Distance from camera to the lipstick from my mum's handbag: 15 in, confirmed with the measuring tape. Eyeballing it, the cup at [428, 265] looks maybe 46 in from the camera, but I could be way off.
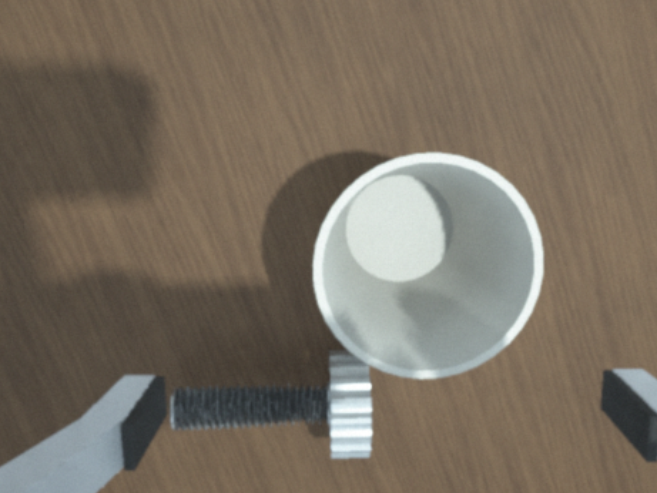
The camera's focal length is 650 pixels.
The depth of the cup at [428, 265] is 12 in.
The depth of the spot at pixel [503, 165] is 11.8 in.
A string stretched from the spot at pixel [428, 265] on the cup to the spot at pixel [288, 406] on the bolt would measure 3.6 in.
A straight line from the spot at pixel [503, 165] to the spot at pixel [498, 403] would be 4.7 in long.
